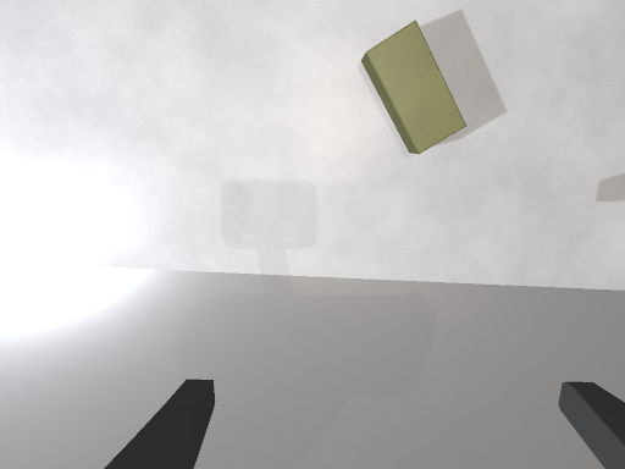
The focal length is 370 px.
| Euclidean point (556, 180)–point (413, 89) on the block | 4.1 inches |
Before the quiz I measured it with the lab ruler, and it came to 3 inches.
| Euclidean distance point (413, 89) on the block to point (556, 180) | 3 inches |
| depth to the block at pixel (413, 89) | 5.1 inches |
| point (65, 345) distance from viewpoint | 7 inches |
